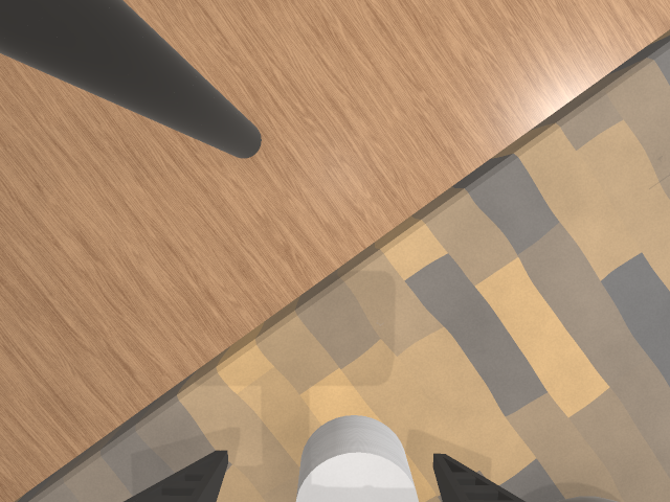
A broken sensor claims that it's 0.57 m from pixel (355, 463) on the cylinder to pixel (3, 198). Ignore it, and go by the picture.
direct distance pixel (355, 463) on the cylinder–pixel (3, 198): 1.273 m
